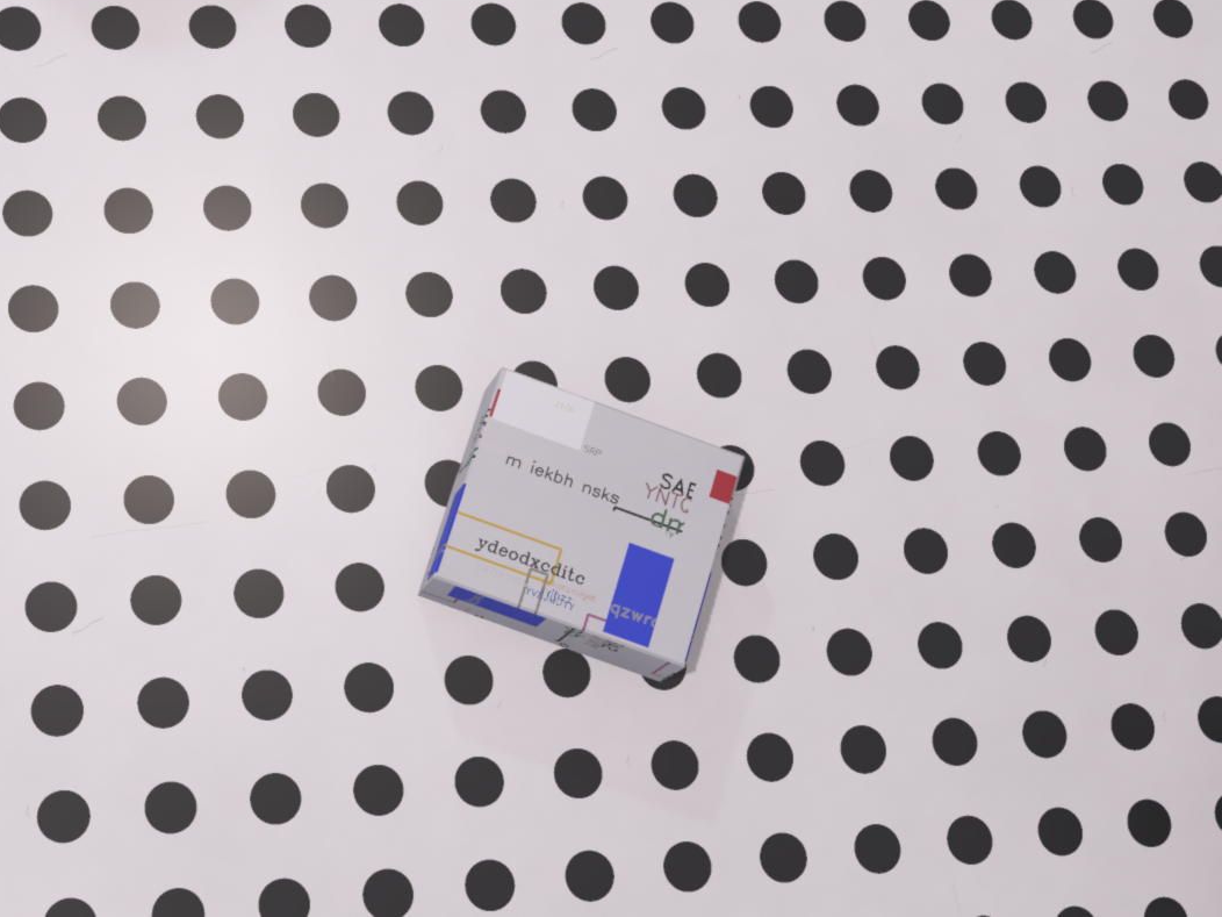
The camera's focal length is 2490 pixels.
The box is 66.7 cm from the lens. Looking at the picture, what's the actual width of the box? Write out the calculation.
Depth = 66.7 cm (from the question)
Endpoints: (455, 479), (711, 570)
Size in the image = √((711 − 455)² + (570 − 479)²) = 272 px
Physical size = depth × size in the image / focal length = 66.7 × 272 / 2490 = 7.3 cm
